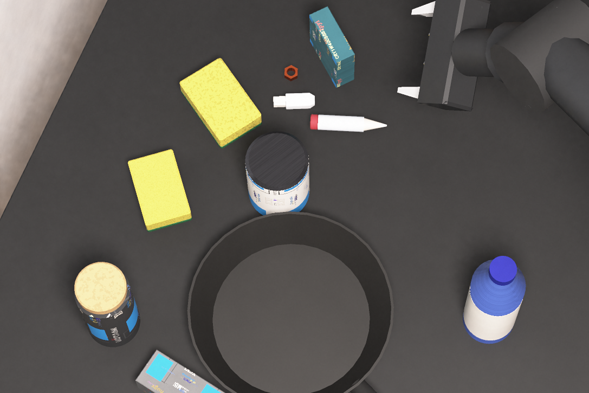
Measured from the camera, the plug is 2.3 m away.
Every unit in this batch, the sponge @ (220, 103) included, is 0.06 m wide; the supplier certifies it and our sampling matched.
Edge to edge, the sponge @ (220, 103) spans 0.06 m.
